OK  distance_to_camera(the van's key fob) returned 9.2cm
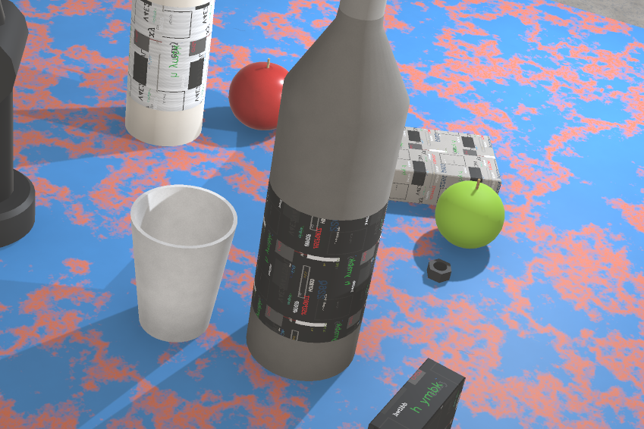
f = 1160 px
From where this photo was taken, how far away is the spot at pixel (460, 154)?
112.5cm.
